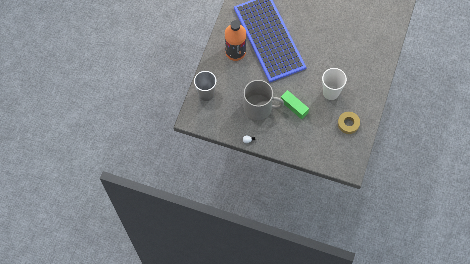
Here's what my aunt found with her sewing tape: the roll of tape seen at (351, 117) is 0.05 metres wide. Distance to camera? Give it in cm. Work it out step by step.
Physical span ≈ 5.0 cm (as stated)
Edge pixels: (338, 119), (359, 126)
Span in the image = √((359 - 338)² + (126 - 119)²) = 22 px
Focal length ≈ 800 px
Depth = focal length × physical span / span in the image = 800 × 5.0 / 22 = 181.8 cm
